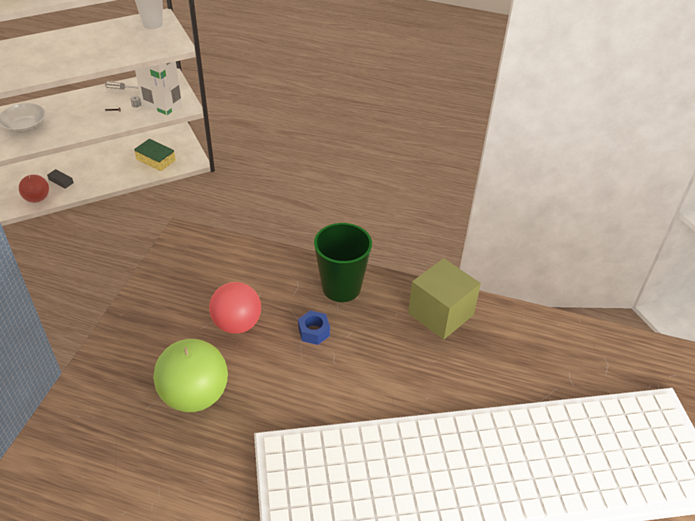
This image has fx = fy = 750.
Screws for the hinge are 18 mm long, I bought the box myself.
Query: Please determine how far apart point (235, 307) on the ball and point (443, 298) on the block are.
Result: 224 mm
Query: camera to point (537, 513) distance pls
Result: 679 mm
